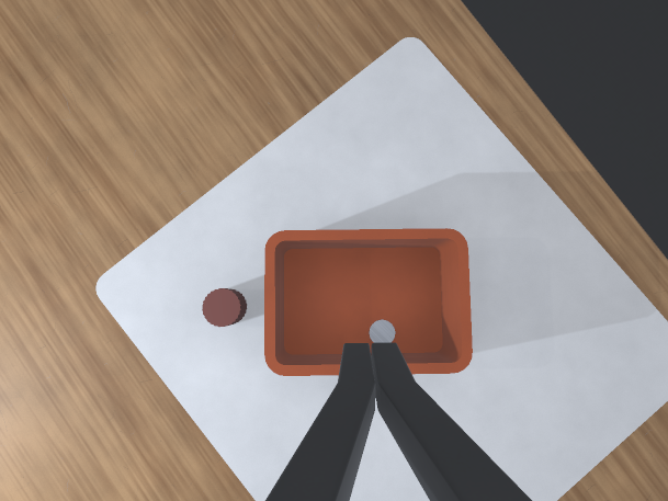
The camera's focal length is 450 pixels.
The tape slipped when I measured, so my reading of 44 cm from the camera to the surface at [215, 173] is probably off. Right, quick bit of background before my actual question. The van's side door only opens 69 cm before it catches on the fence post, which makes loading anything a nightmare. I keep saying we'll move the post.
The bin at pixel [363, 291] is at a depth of 37 cm.
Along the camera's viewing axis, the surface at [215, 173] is 38.3 cm out.
